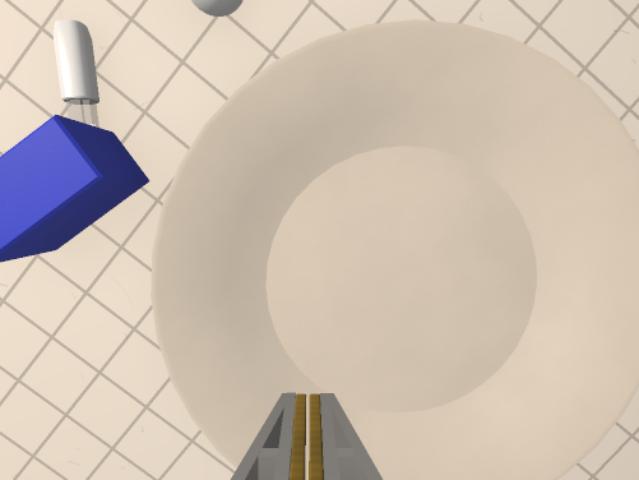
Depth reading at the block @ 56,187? approx. 0.17 m
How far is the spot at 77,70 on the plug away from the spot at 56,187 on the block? approx. 0.07 m
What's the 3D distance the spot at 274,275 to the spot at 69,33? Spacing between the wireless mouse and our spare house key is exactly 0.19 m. approx. 0.15 m
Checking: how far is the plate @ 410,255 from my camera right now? approx. 0.22 m
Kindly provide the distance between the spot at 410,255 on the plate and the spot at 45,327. approx. 0.21 m
